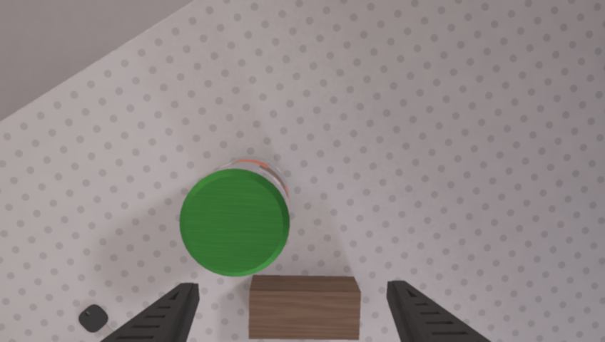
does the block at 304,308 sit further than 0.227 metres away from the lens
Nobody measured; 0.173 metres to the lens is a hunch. yes
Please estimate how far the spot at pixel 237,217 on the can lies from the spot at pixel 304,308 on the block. 0.131 metres
